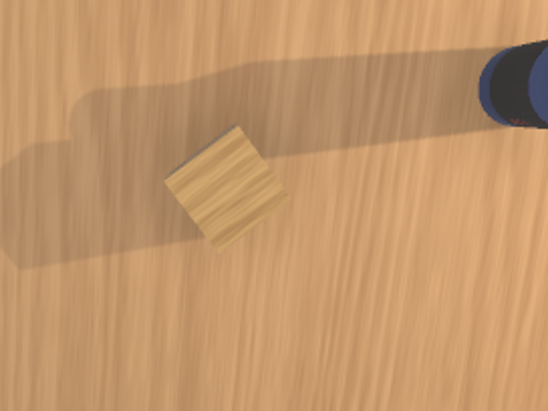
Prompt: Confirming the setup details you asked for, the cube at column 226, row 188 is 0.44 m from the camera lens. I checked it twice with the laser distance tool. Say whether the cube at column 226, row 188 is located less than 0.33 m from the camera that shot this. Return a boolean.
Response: False

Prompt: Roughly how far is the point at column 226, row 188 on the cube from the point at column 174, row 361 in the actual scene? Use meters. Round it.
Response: 0.17

